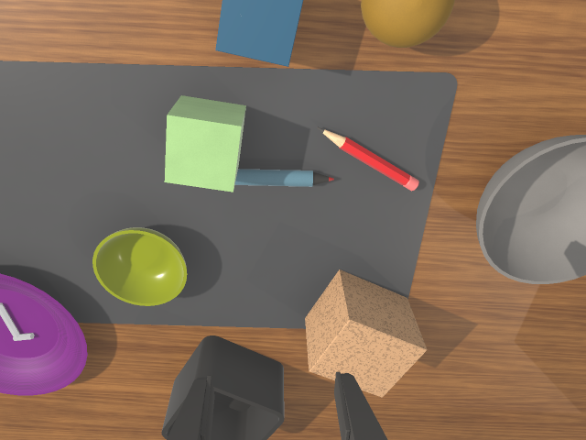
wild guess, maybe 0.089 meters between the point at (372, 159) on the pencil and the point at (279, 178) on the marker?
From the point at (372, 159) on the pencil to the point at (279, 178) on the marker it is 0.075 meters.
